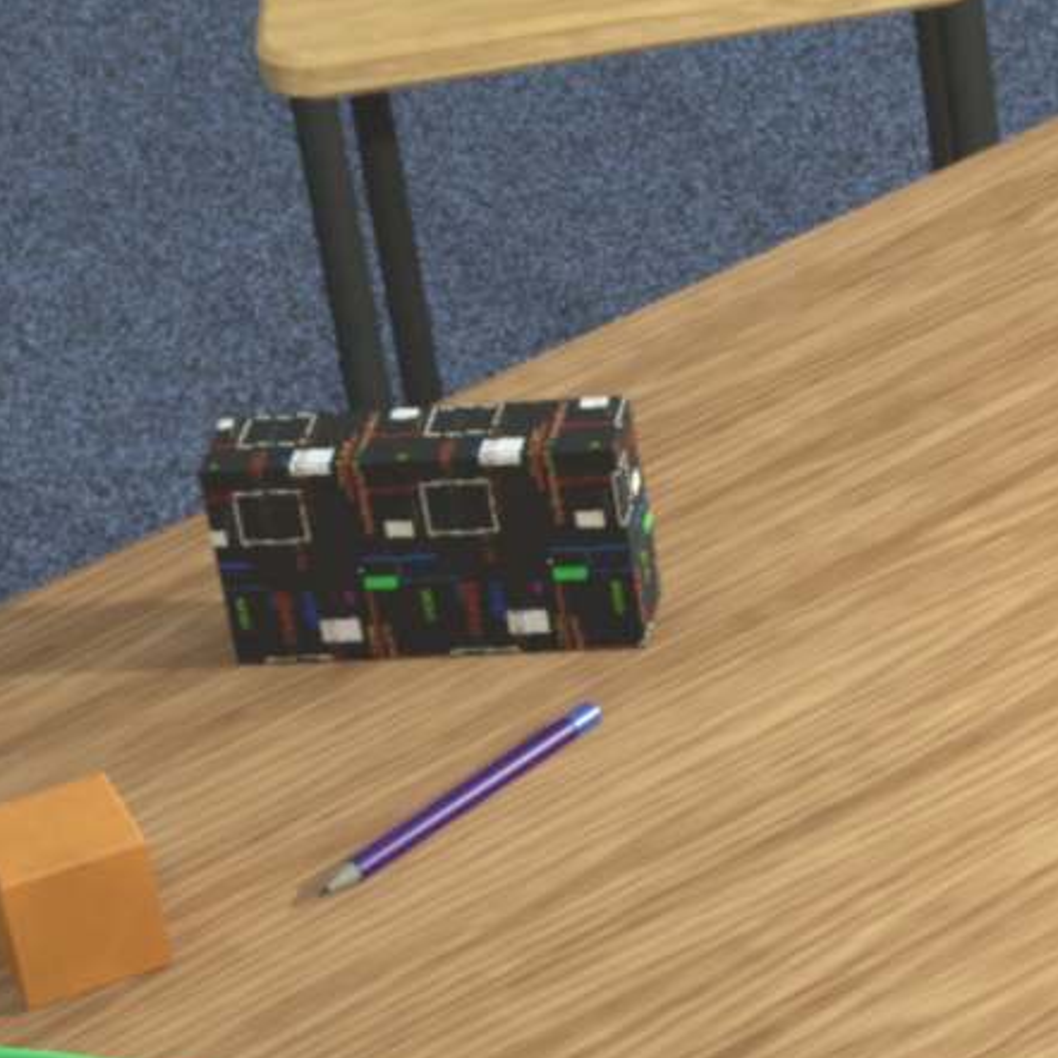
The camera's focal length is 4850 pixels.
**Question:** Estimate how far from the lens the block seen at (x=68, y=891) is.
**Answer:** 5.5 feet

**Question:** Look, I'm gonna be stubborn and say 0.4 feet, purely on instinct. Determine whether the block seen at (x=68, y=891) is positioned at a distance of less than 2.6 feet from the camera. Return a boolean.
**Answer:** false

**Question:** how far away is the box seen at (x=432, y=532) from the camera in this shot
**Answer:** 6 feet

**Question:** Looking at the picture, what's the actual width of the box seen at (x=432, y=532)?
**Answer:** 0.3 feet

